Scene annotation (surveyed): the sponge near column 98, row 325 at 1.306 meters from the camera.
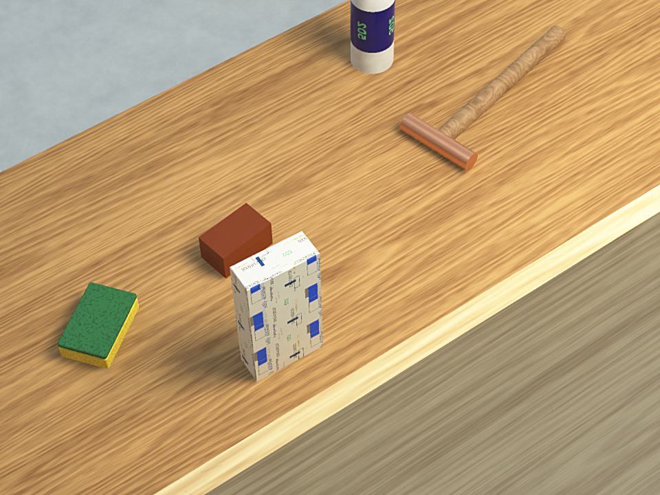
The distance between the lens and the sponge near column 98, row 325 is 1.306 meters.
